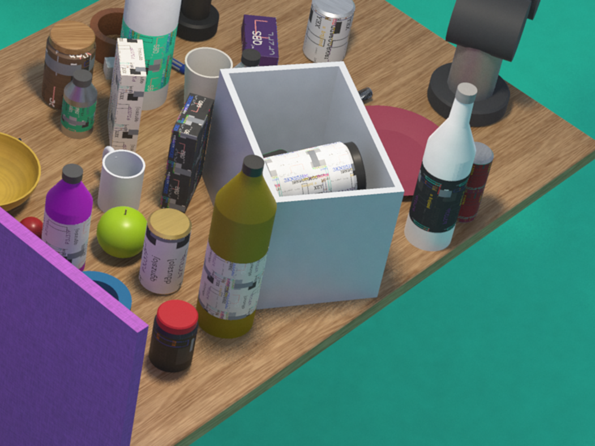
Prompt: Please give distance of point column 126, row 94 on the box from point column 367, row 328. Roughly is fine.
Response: 1.2 meters

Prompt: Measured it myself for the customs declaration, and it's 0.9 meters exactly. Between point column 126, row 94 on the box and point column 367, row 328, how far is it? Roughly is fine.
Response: 0.9 meters

